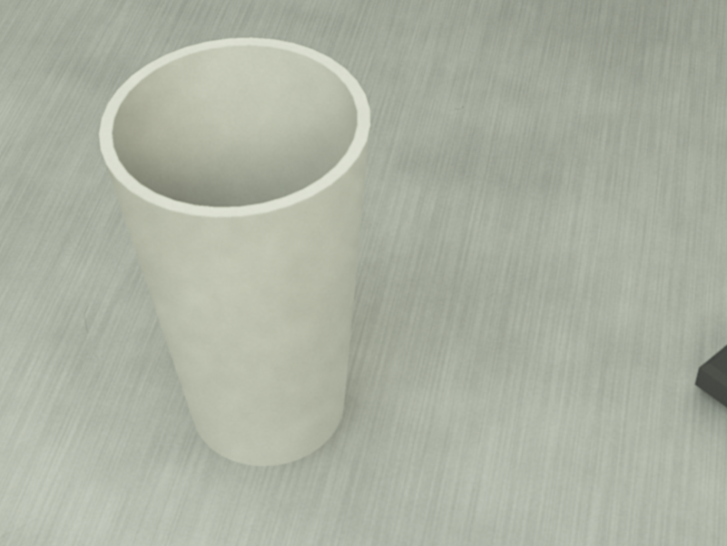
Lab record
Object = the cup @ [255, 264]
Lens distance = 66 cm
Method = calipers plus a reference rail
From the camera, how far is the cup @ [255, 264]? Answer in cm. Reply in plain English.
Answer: Depth: 66 cm.
